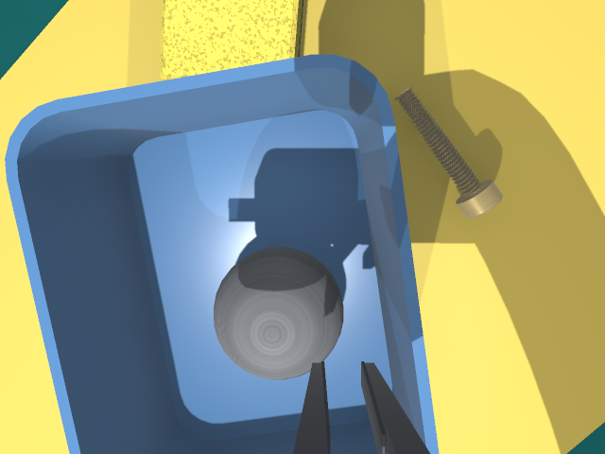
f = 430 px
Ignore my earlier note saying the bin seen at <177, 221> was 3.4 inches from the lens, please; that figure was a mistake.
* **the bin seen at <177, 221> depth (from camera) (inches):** 8.4
